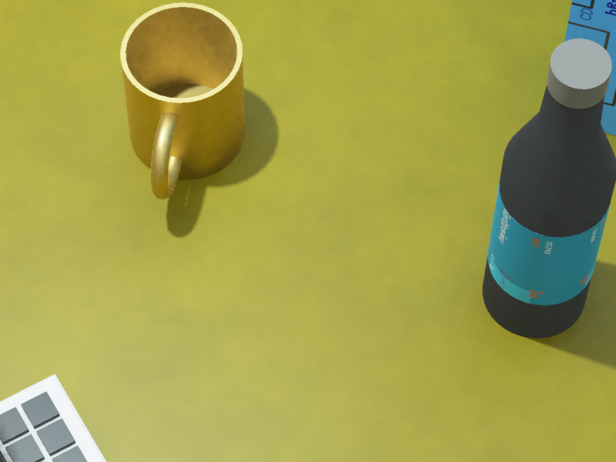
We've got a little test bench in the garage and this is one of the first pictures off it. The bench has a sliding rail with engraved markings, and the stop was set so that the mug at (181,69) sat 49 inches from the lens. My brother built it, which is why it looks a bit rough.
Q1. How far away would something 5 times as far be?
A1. 245 inches

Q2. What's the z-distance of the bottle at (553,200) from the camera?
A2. About 42 inches

